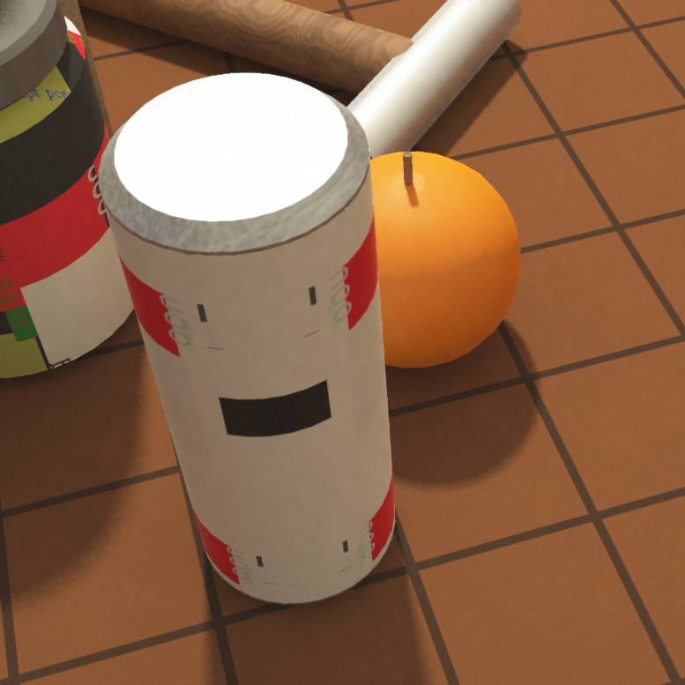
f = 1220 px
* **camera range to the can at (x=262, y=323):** 0.24 m
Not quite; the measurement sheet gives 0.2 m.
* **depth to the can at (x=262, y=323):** 0.2 m
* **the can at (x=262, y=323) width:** 0.04 m
